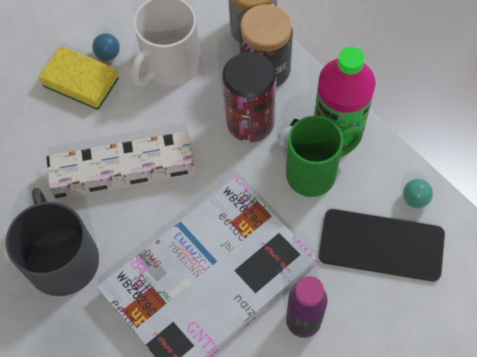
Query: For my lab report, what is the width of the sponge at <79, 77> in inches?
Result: 2.5 in.
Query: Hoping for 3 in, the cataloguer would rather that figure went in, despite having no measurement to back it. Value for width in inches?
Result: 2.5 in.
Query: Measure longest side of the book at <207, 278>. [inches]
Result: 8.8 in.
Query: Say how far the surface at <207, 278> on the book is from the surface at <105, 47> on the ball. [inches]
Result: 14.3 in.
